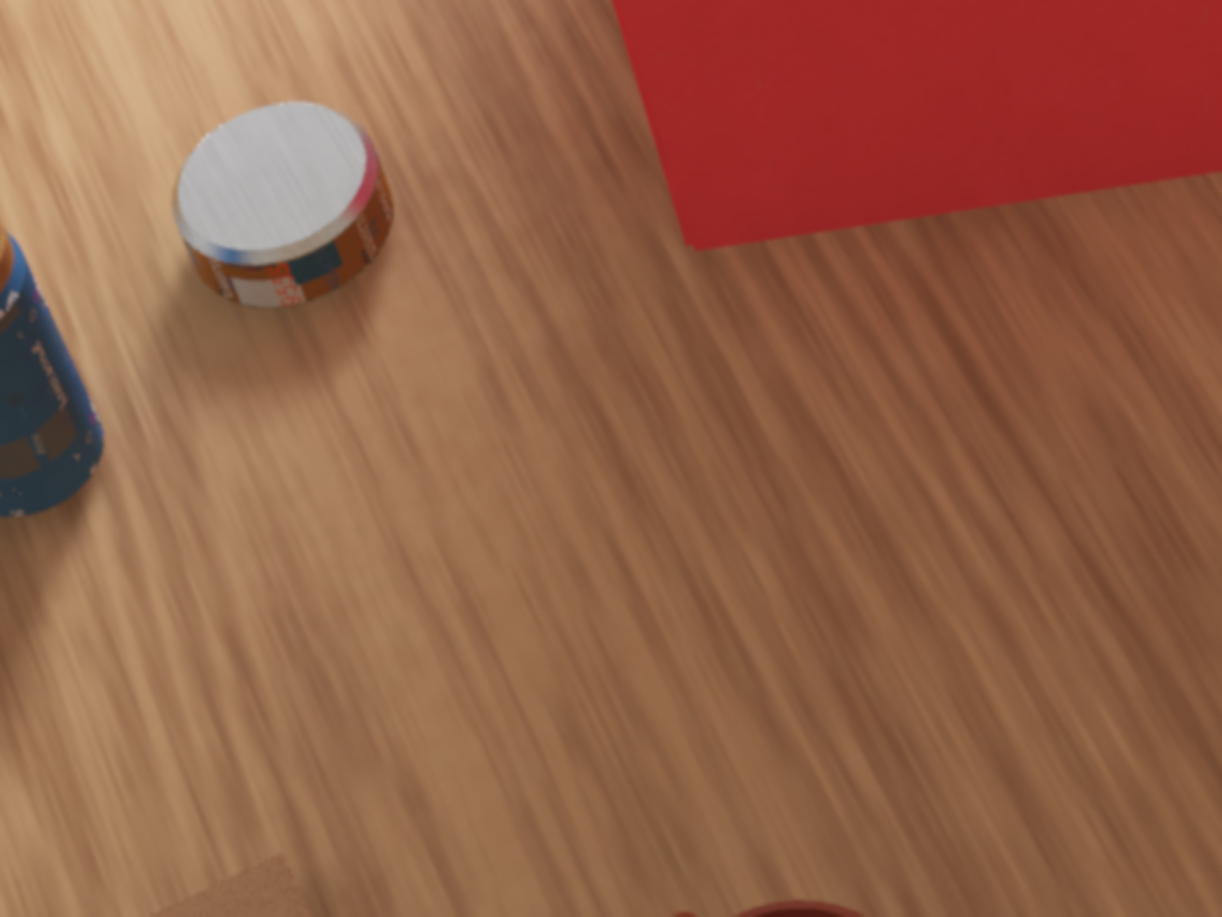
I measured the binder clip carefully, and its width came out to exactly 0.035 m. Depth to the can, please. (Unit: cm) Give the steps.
Physical span ≈ 8.2 cm
Opposite edges: (186, 243), (380, 166)
Apparent span = √((380 − 186)² + (243 − 166)²) = 209 px
Focal length ≈ 4870 px
Depth = focal length × physical span ÷ apparent span = 4870 × 8.2 ÷ 209 = 191.1 cm
